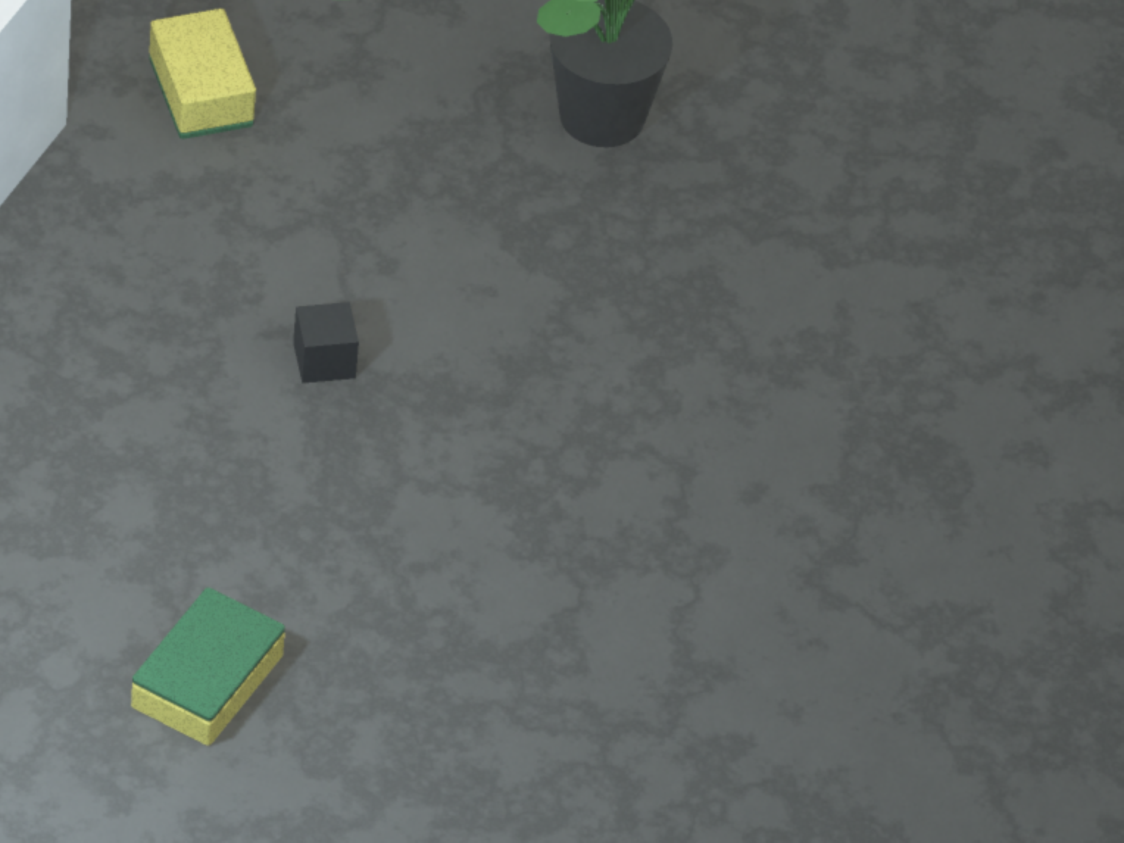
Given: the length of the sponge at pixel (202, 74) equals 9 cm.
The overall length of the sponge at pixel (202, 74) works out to 9 cm.
